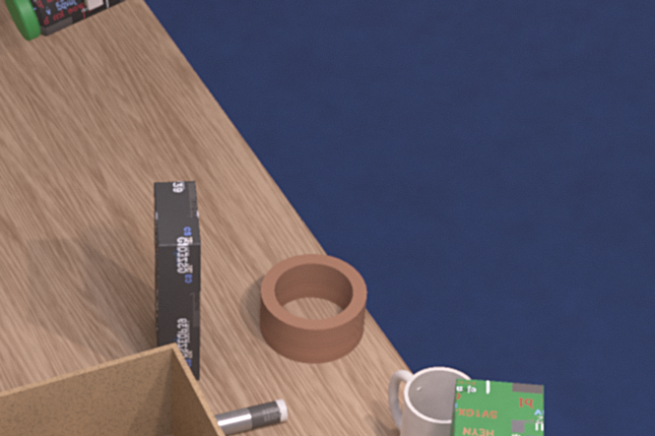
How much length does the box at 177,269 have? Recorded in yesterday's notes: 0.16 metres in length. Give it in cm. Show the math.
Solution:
True size ≈ 16.0 cm, as given
So the length is 16.0 cm.
